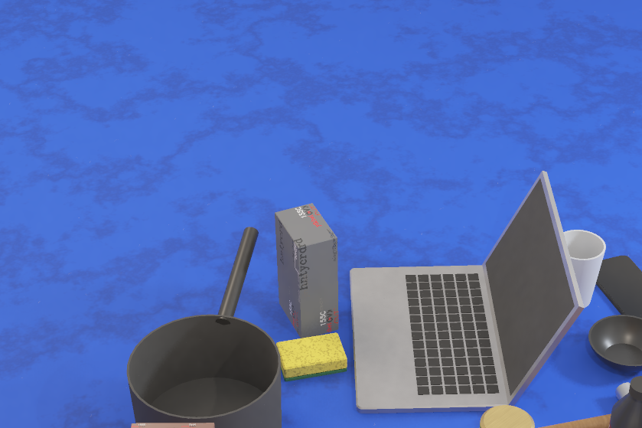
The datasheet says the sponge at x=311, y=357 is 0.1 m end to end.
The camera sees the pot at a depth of 2 m.
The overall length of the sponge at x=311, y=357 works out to 0.1 m.
